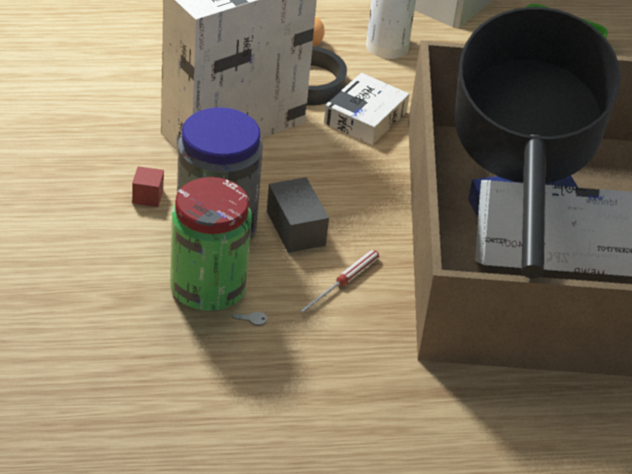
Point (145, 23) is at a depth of 1.95 metres.
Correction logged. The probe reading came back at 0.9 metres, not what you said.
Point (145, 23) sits 0.9 metres from the camera.
